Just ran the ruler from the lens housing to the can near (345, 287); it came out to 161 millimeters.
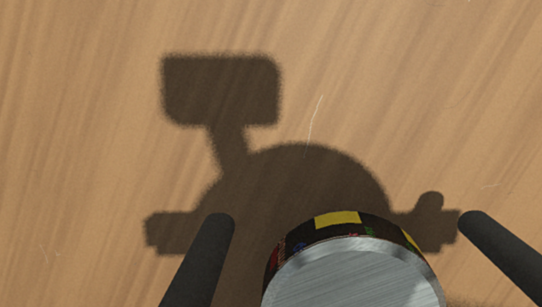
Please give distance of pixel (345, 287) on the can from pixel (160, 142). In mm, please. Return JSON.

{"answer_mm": 108}

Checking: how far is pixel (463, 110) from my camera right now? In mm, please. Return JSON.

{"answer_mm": 172}

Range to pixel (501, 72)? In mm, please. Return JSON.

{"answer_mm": 167}

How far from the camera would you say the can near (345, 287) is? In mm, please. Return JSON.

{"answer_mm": 161}

